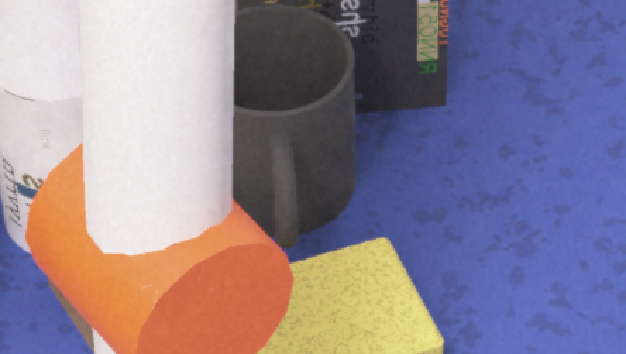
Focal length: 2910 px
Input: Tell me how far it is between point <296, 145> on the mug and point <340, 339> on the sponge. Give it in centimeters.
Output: ~9.3 centimeters
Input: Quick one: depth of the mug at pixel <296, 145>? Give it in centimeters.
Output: ~129 centimeters
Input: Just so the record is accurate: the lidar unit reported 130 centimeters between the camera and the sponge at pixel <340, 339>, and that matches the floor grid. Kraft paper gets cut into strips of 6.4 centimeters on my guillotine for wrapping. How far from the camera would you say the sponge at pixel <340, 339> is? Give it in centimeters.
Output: 130 centimeters
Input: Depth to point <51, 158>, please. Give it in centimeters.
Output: ~132.1 centimeters
